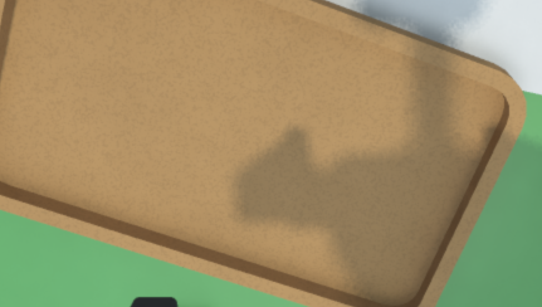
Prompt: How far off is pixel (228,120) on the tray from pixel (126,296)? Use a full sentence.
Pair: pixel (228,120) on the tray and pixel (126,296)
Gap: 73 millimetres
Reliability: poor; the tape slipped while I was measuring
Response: From pixel (228,120) on the tray to pixel (126,296) it is 102 millimetres.

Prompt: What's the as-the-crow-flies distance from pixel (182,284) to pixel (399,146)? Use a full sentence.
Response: The direct distance between pixel (182,284) and pixel (399,146) works out to 119 millimetres.

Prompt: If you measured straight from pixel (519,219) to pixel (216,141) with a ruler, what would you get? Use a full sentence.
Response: Measured in 3D, the distance from pixel (519,219) to pixel (216,141) is 136 millimetres.

